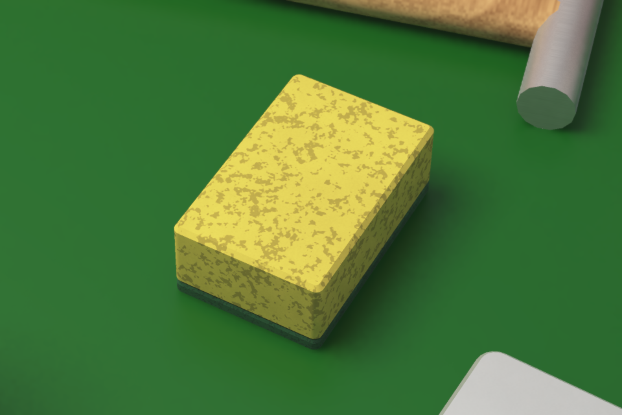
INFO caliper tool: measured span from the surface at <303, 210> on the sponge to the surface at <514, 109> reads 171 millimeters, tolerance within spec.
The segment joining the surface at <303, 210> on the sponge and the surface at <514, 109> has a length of 171 millimeters.
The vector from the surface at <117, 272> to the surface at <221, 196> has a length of 71 millimeters.
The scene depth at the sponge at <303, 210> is 952 millimeters.
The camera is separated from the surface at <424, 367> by 949 millimeters.
